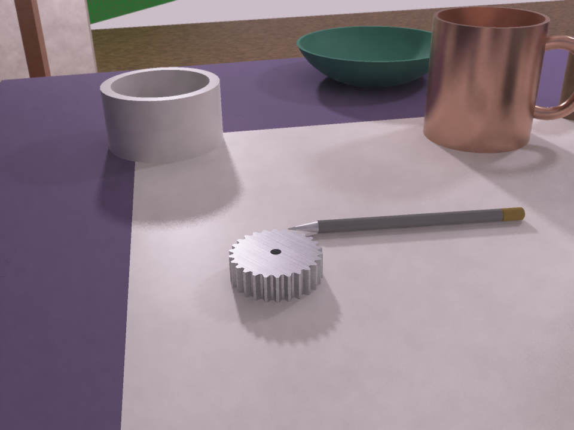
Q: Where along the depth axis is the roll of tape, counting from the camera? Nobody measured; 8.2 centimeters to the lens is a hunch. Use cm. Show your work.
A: True size ≈ 8.8 cm
Edges: (104, 119), (221, 110)
Size in the image = √((221 − 104)² + (119 − 110)²) = 117 px
Focal length ≈ 650 px
Distance = focal length × true size ÷ size in the image = 650 × 8.8 ÷ 117 = 48.9 cm
